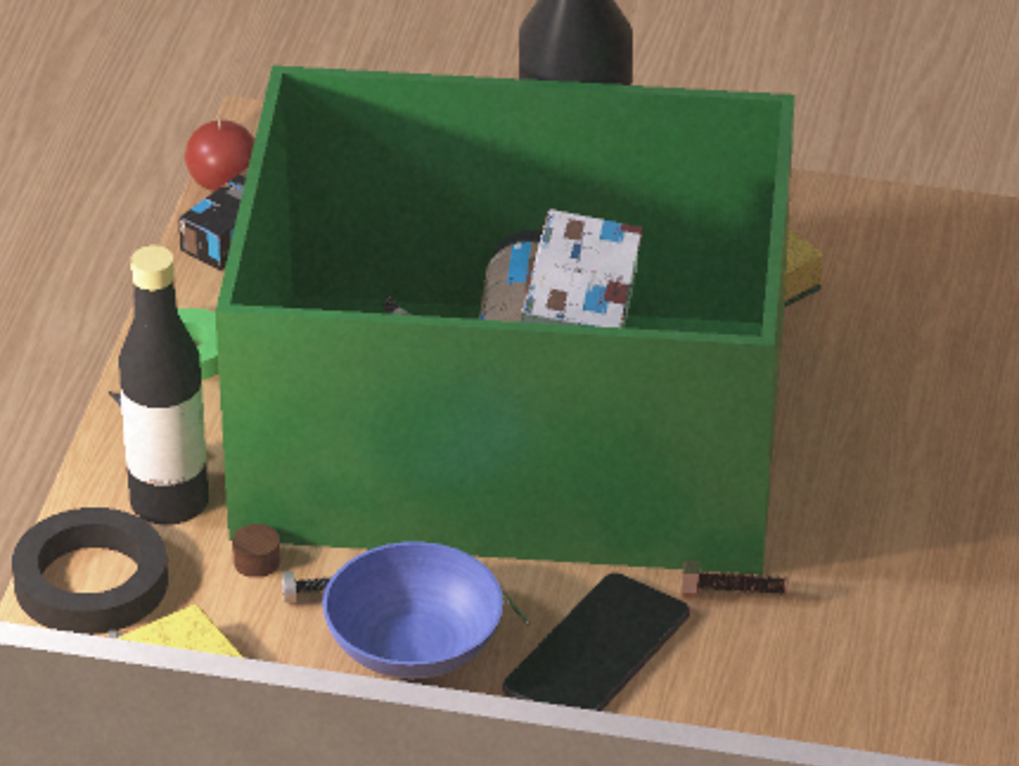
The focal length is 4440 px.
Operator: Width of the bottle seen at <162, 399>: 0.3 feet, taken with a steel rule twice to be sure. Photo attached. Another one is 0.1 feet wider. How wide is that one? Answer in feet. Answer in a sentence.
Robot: Going by the figure you gave, it's 0.4 feet.
